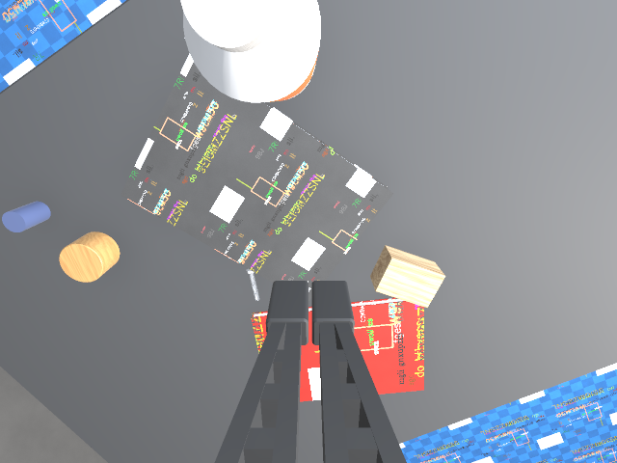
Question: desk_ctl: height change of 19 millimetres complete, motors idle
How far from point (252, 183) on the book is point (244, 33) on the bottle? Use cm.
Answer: 19 cm

